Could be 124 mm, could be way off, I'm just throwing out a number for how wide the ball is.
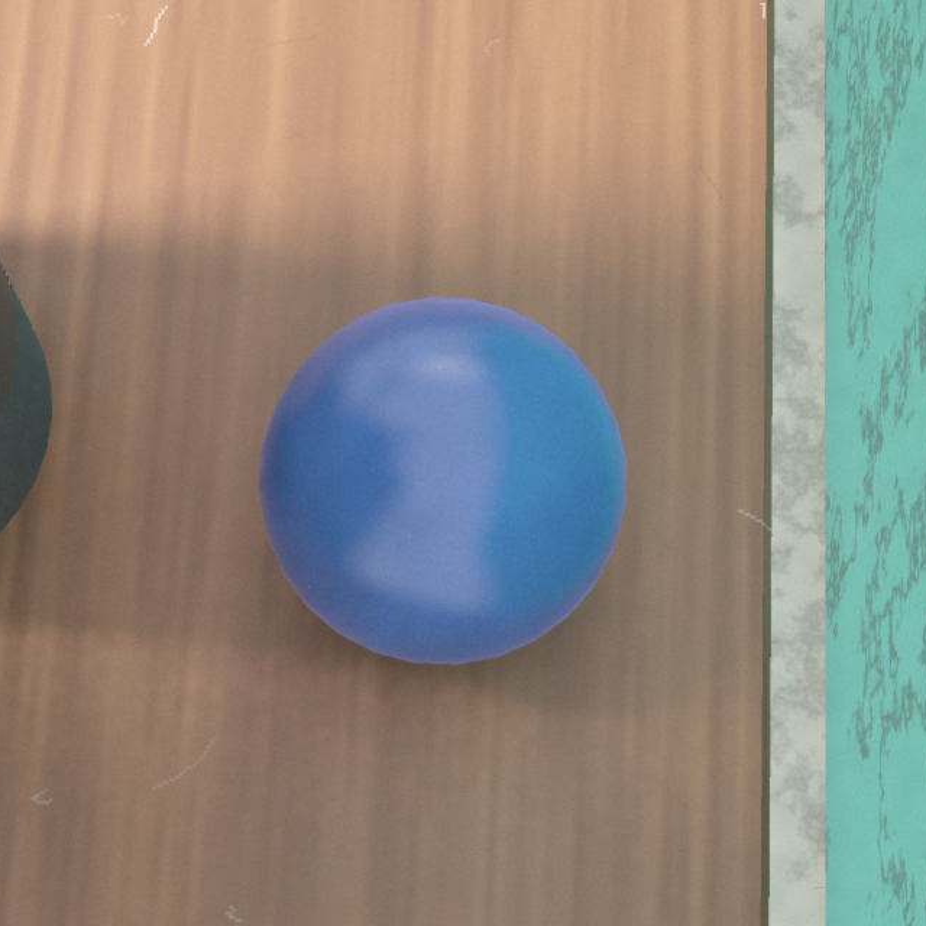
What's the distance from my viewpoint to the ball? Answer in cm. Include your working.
Actual size ≈ 6.4 cm
Edges: (259, 481), (625, 481)
Size in the image = 625 - 259 = 366 px
Focal length ≈ 2140 px
Depth = focal length * actual size / size in the image = 2140 * 6.4 / 366 = 37.4 cm
